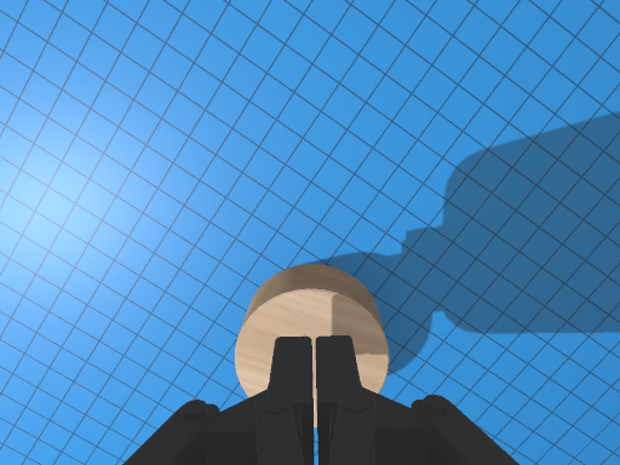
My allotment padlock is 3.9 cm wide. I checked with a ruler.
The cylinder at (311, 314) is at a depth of 14.1 cm.
